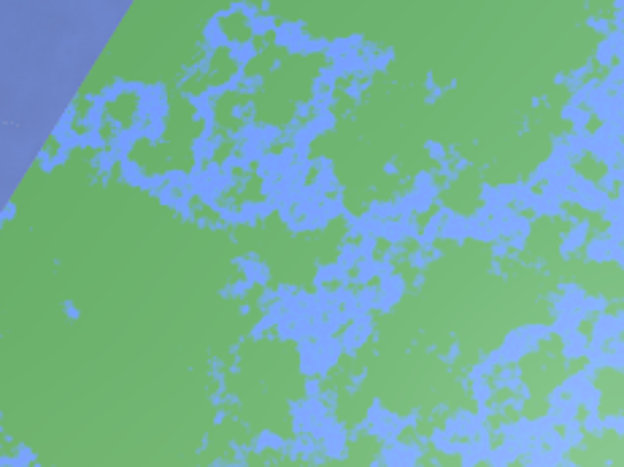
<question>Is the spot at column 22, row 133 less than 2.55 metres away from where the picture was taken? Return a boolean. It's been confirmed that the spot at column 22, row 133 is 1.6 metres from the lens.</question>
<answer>True.</answer>
